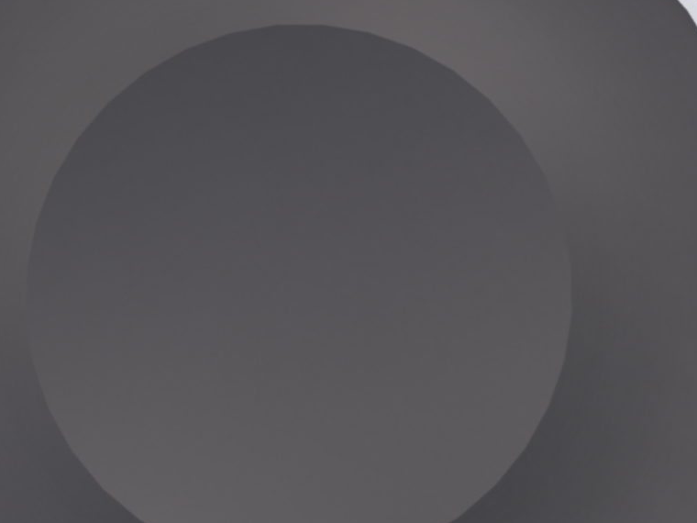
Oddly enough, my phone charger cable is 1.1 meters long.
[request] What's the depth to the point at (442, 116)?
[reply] 0.453 meters
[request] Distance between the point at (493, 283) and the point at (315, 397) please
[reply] 0.059 meters
